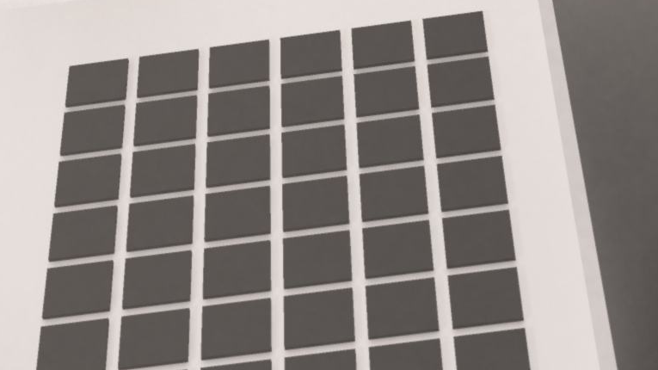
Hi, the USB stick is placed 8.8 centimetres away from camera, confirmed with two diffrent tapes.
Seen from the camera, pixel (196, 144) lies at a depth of 50.3 centimetres.
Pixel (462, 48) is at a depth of 51.4 centimetres.
